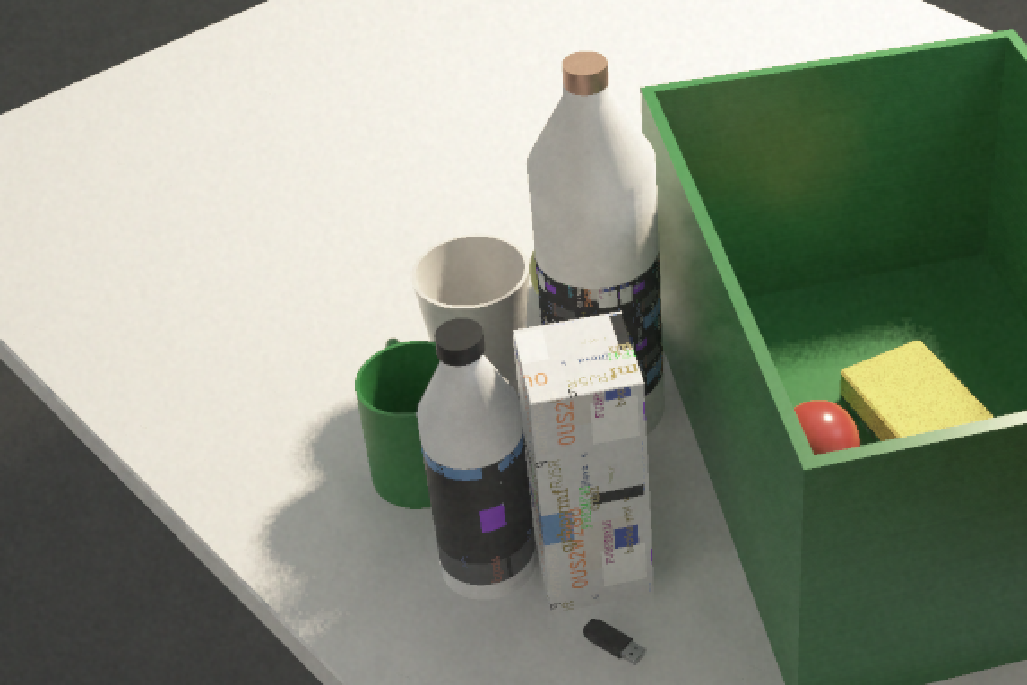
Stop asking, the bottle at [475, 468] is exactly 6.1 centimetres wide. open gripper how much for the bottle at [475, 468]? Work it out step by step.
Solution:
Actual size = 6.1 cm (as stated)
Answer: 6.1 cm
